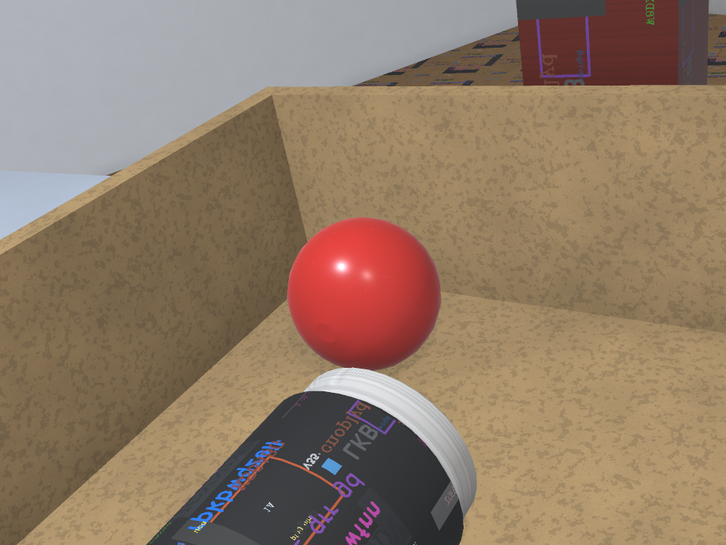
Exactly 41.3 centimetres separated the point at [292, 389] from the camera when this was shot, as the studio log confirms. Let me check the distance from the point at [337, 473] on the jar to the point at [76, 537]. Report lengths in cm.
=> Around 16.5 centimetres.
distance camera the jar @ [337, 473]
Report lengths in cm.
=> Around 24.3 centimetres.
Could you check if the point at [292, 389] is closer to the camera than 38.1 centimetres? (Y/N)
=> N.
